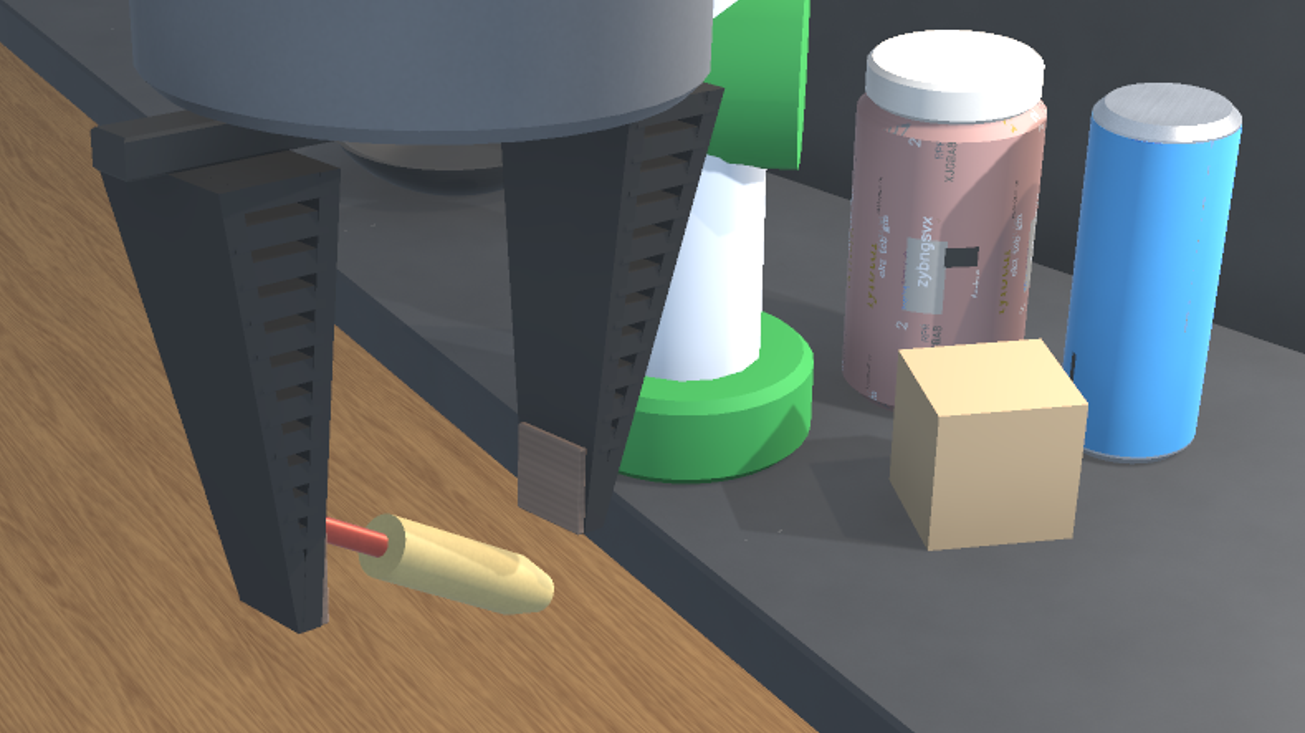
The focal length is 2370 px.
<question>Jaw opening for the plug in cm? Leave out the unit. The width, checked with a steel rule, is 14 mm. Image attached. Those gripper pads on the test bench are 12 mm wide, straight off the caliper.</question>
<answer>1.4</answer>
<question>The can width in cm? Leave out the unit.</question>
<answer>6.9</answer>
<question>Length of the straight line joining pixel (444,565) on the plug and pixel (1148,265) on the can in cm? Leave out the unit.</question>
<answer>73.5</answer>
